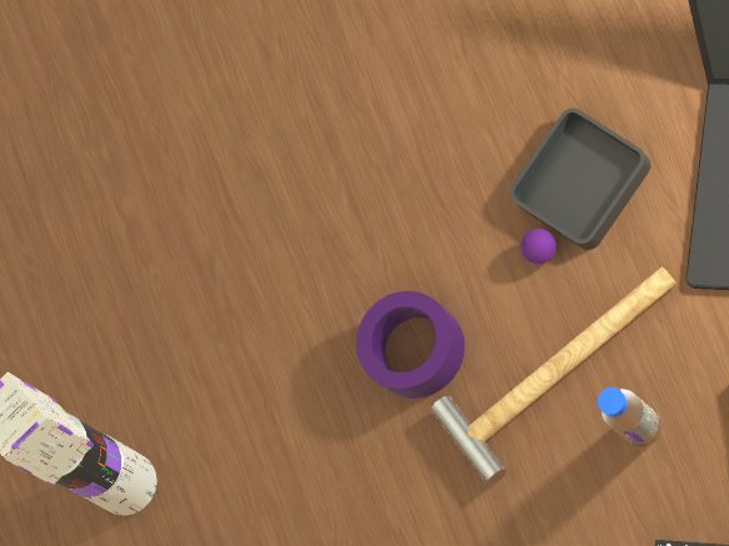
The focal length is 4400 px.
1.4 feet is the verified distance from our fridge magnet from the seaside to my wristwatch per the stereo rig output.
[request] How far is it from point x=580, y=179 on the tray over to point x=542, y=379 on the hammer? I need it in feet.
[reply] 0.8 feet.
